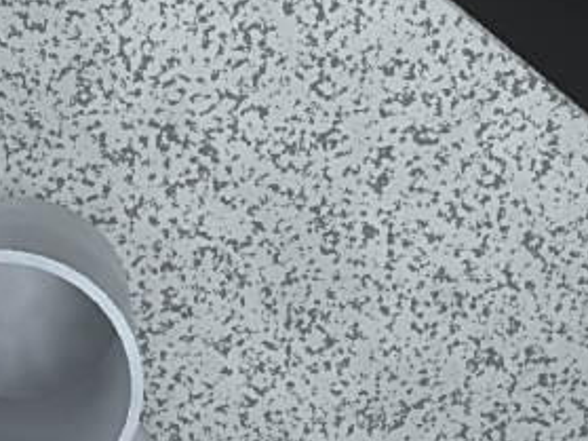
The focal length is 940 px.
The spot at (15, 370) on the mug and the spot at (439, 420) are 14.9 cm apart.
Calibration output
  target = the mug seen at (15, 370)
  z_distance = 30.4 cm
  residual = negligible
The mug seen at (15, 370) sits 30.4 cm from the camera.
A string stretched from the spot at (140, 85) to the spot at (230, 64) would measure 2.9 cm.
